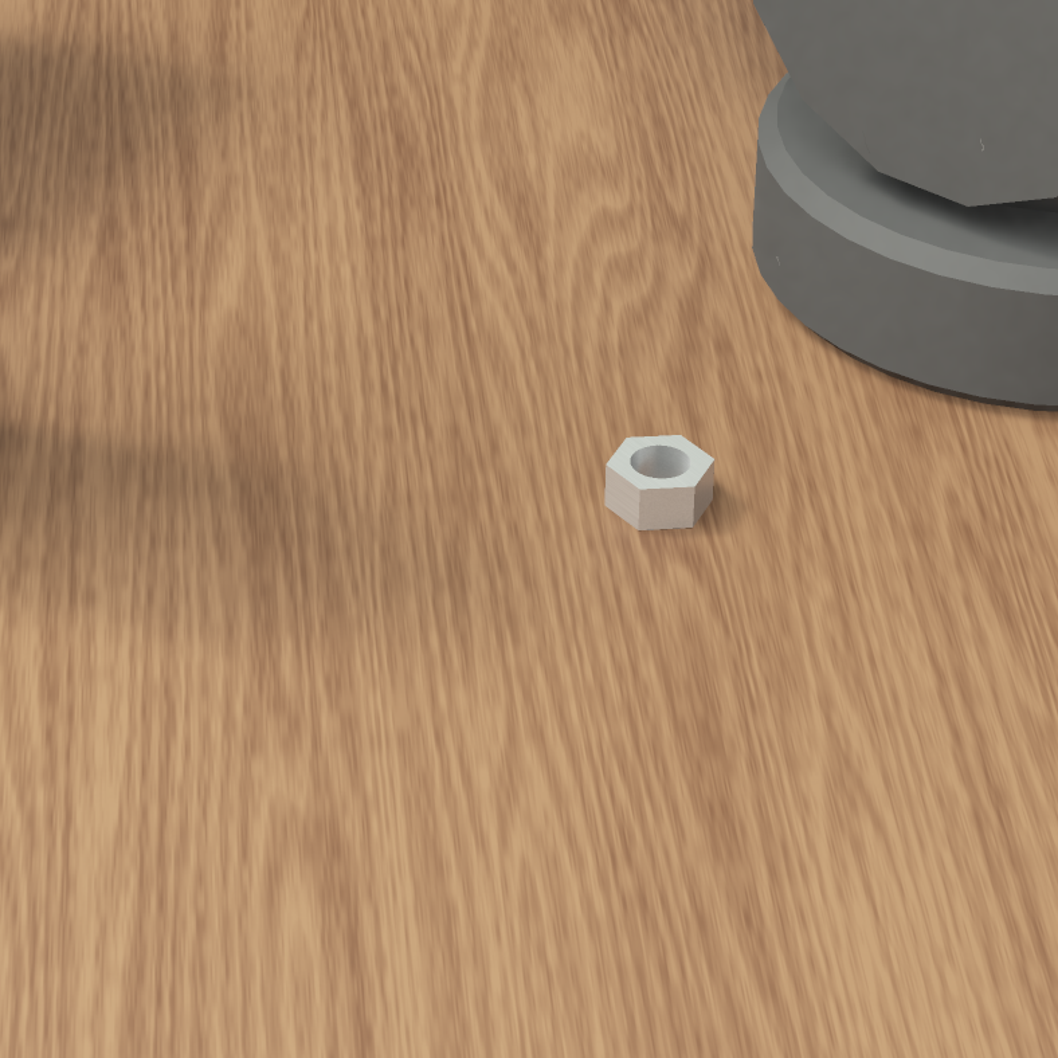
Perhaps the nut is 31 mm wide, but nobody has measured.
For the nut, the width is 21 mm.
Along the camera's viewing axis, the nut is 729 mm out.
